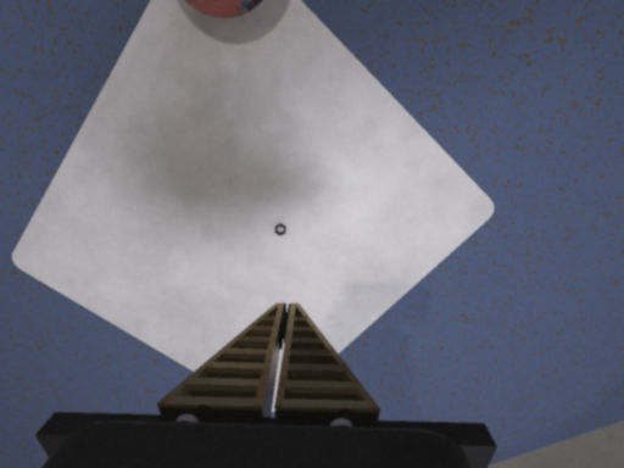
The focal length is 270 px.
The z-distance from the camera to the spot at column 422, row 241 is 25.3 centimeters.
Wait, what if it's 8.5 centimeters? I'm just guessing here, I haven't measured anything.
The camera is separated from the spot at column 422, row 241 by 25.3 centimeters.
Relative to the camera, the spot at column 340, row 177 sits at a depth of 23.3 centimeters.
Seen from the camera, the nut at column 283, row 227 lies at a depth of 24.2 centimeters.
